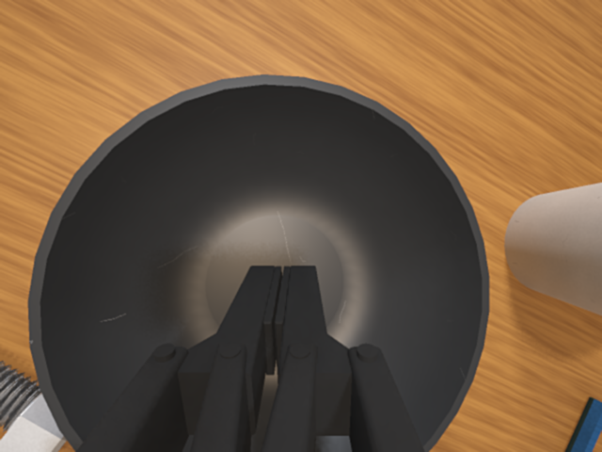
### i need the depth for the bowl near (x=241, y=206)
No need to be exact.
13 cm

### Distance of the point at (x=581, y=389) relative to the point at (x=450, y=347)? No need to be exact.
11 cm

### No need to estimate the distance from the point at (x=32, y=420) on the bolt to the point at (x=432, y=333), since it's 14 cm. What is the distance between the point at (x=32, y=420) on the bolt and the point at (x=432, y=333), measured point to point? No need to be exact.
14 cm

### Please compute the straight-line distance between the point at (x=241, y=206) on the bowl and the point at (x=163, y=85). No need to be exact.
6 cm

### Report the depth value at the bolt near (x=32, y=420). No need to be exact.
10 cm

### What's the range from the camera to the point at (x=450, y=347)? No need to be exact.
12 cm

